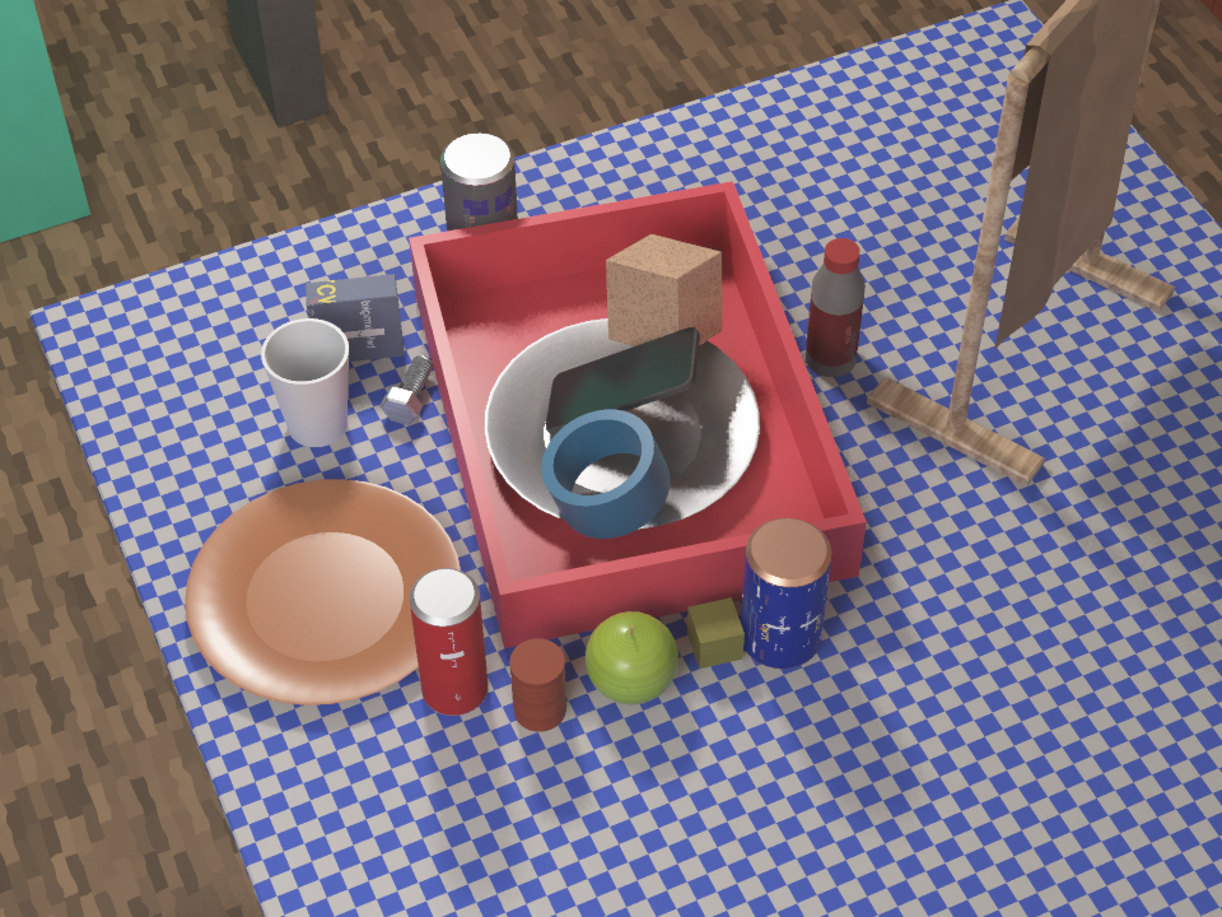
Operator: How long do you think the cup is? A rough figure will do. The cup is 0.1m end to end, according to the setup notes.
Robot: 0.1m.
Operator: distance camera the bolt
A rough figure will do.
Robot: 1.7m.
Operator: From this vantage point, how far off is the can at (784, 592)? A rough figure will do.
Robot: 1.5m.
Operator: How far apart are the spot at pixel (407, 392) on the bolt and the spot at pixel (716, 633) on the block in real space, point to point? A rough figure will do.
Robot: 0.3m.
